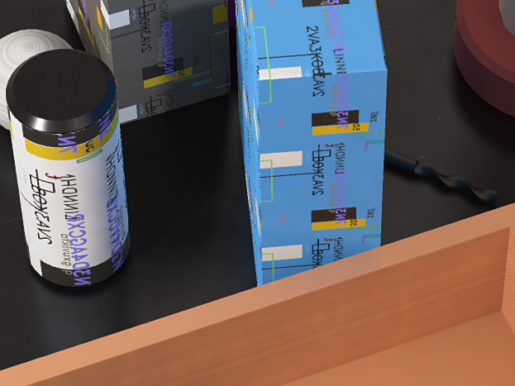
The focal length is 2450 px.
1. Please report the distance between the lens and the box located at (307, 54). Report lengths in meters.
1.096 metres
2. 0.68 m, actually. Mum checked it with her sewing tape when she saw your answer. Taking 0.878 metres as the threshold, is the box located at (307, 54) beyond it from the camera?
no
